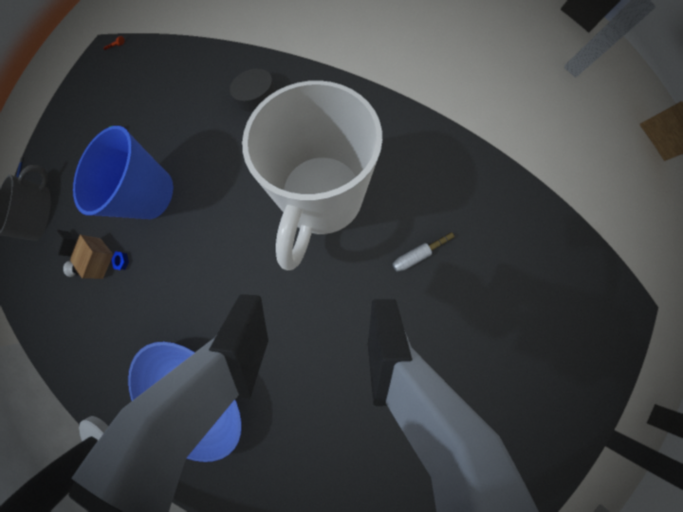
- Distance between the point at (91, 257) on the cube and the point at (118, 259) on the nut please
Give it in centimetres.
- 3.5 cm
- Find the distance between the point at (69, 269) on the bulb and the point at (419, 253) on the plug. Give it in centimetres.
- 41.8 cm
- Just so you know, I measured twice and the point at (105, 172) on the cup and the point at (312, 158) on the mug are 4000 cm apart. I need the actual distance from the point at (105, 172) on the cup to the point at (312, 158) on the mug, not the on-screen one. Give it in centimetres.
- That 4000 cm doesn't fit this picture. I'd estimate 22 cm.
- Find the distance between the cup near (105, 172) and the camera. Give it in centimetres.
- 19.2 cm
